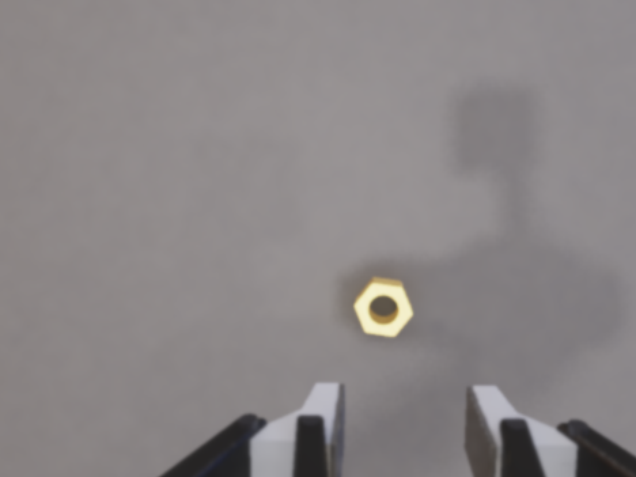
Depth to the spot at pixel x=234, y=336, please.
About 27 centimetres
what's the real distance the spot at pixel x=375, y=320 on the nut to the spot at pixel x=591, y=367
About 12.1 centimetres
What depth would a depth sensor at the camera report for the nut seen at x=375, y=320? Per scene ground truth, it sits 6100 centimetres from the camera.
About 24.8 centimetres, going by the photo. Is 6100 centimetres a typo?
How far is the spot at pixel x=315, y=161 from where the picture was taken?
About 24.7 centimetres
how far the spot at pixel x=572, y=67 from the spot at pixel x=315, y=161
About 14 centimetres
